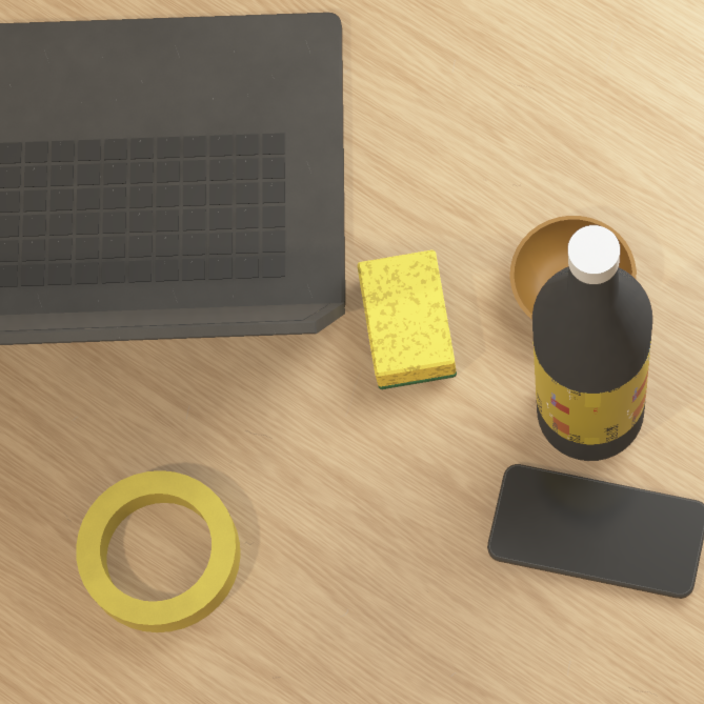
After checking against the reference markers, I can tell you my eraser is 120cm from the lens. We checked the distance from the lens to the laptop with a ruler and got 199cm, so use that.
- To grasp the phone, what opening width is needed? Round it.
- 8cm.
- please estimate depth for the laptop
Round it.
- 199cm.
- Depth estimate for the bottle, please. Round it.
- 170cm.
